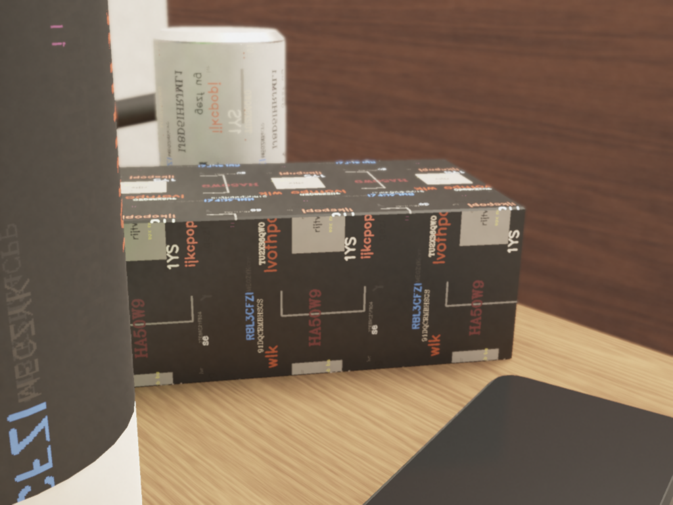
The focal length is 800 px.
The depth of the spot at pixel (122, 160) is 3.325 m.
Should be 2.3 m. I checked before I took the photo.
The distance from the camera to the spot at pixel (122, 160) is 2.3 m.
